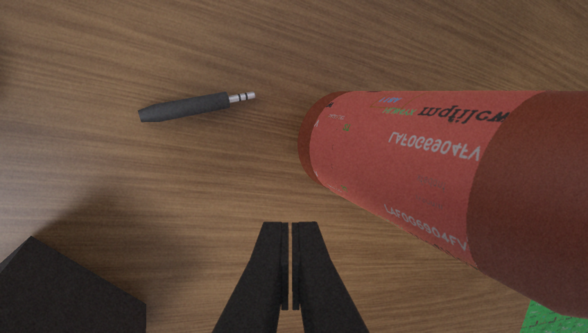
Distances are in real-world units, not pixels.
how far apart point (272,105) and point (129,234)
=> In the real scene, point (272,105) and point (129,234) are separated by 3.7 in, point to point.
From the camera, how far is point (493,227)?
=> The depth of point (493,227) is 3 in.
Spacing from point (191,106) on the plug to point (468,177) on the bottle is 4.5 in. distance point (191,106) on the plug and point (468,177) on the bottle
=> The Euclidean distance from point (191,106) on the plug to point (468,177) on the bottle measures 4.5 in.
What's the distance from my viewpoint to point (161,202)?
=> Point (161,202) has a depth from the camera of 6 in.
